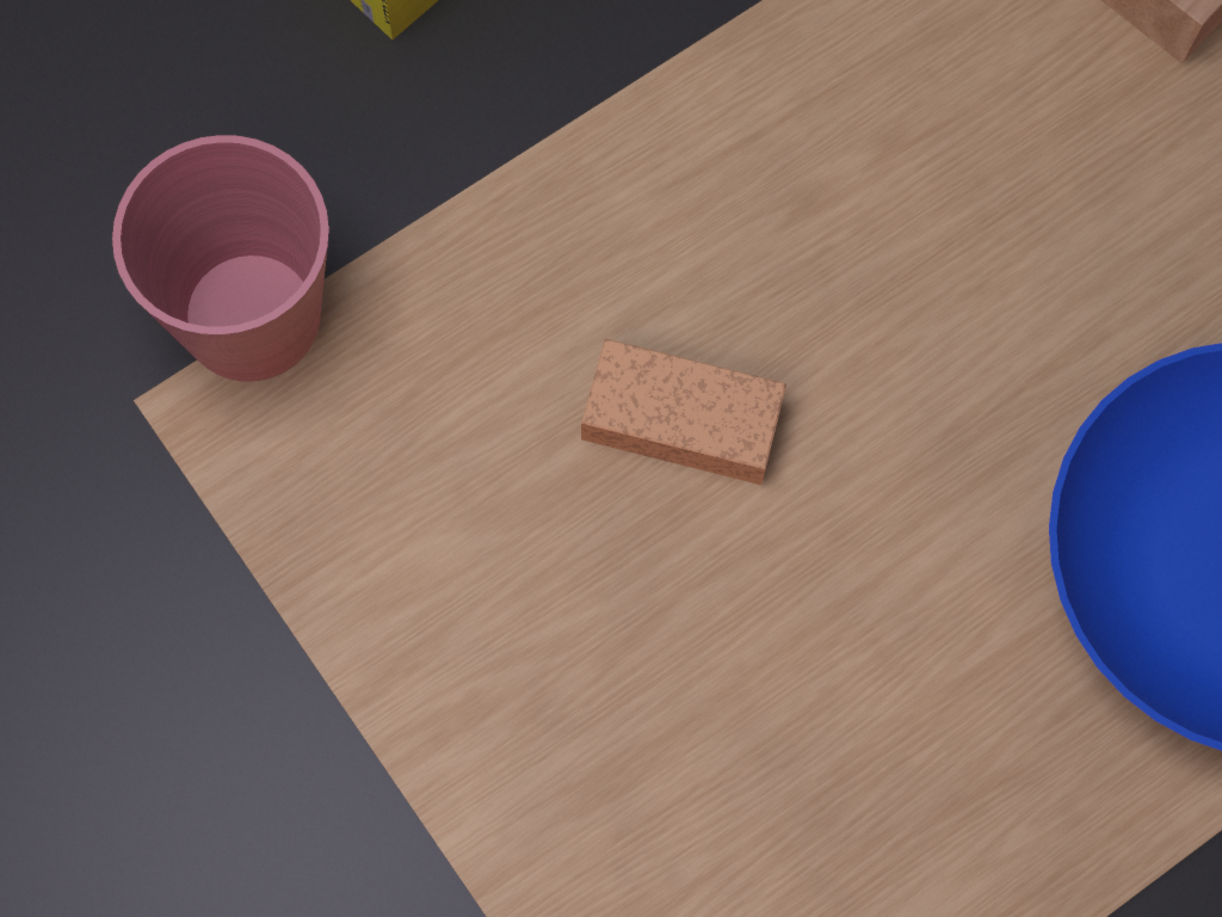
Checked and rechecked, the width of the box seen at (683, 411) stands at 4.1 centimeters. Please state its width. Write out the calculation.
True size = 4.1 cm, as given
Answer: 4.1 cm
